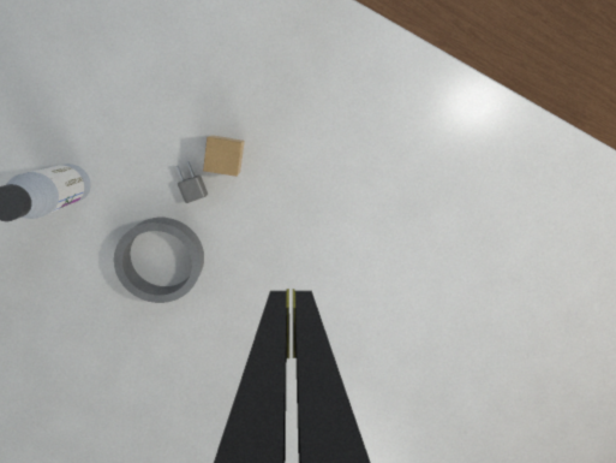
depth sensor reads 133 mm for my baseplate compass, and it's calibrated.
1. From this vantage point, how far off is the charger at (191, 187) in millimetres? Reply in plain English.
The charger at (191, 187) sits about 417 mm away.
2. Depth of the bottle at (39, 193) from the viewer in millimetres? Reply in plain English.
I'd say 340 mm.
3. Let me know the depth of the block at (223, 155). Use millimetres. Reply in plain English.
Around 392 mm.
